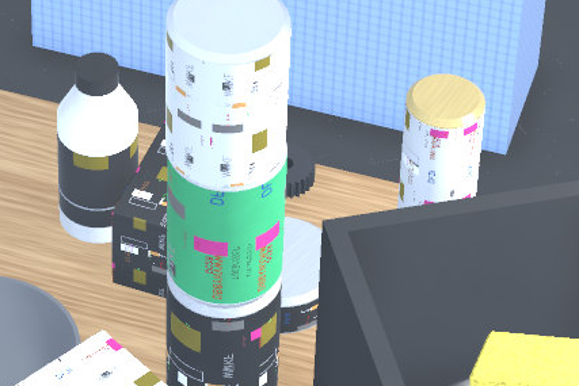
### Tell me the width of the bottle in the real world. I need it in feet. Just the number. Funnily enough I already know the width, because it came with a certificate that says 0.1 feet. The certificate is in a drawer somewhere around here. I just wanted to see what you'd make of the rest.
0.1

